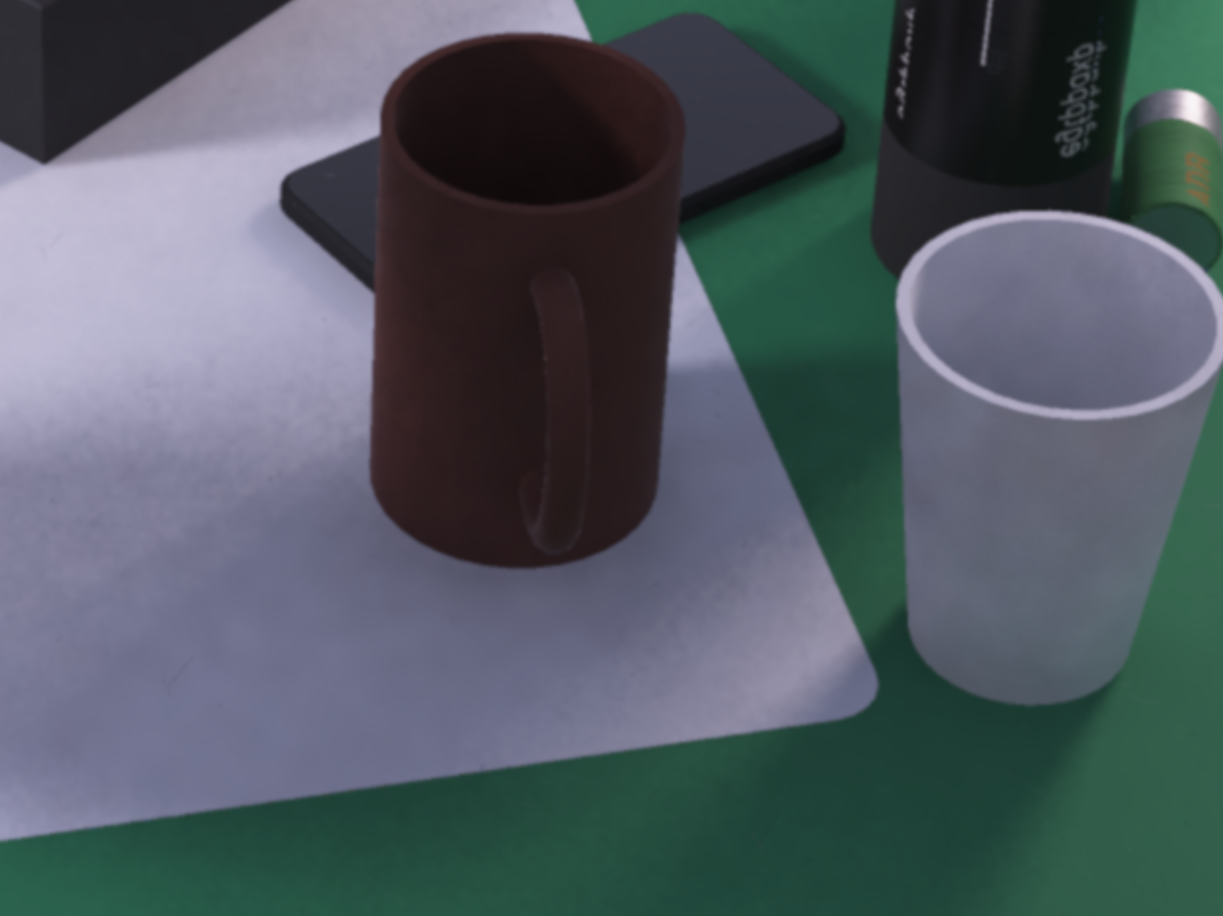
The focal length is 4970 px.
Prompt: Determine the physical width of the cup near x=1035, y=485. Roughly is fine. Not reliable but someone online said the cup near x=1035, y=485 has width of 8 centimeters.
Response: roughly 6 centimeters

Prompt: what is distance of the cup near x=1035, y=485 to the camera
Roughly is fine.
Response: roughly 110 centimeters

